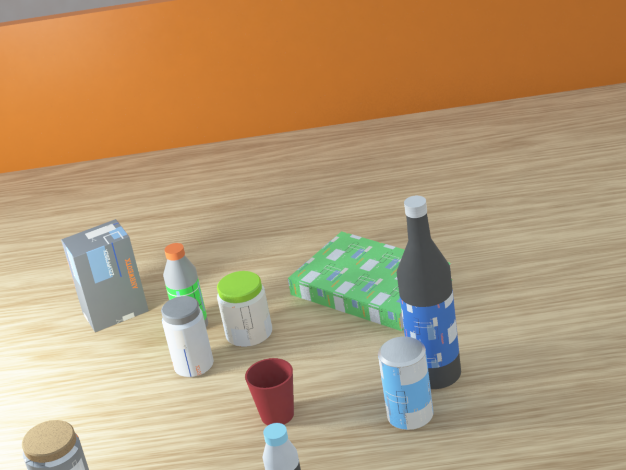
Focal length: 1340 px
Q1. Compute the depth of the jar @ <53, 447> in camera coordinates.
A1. 1.81 metres

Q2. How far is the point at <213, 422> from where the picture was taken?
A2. 1.97 metres

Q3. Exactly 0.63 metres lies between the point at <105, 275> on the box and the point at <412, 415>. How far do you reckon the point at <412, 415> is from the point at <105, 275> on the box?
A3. 0.63 metres

